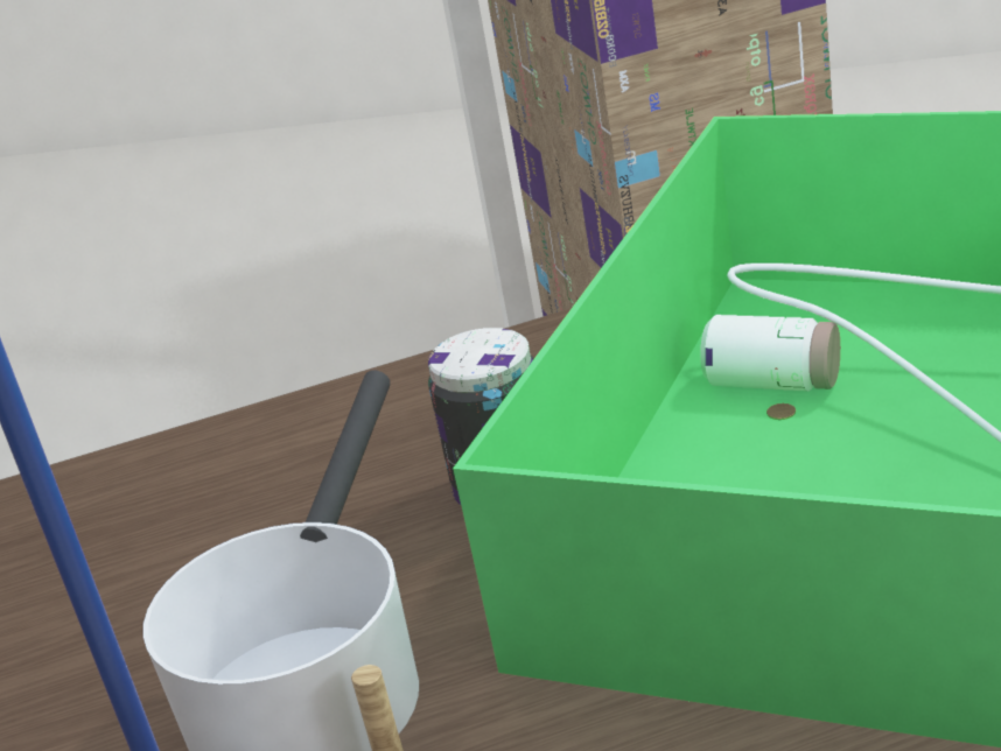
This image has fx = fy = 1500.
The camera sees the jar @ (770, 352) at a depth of 1.249 m.
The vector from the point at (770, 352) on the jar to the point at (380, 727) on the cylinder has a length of 0.506 m.
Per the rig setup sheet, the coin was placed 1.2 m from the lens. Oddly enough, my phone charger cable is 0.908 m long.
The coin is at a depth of 1.2 m.
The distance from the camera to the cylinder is 0.887 m.
